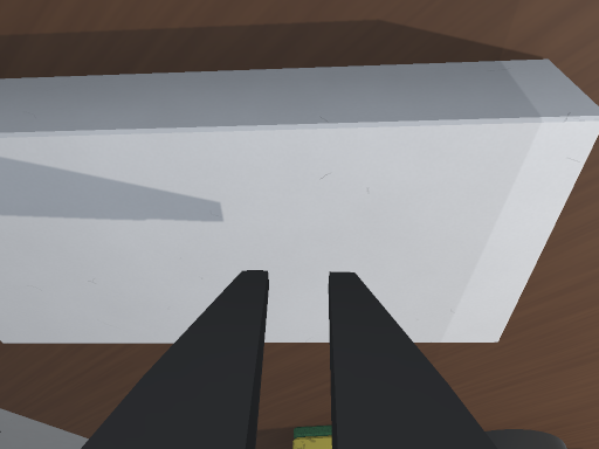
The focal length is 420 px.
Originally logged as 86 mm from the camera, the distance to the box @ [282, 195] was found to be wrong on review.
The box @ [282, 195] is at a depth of 102 mm.
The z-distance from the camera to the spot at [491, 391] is 231 mm.
